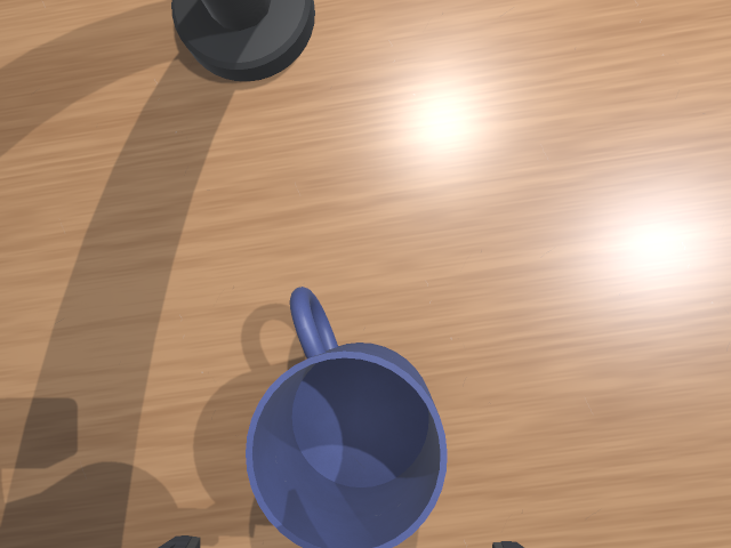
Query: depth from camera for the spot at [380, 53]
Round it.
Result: 35cm
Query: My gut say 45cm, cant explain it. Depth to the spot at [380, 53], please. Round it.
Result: 35cm
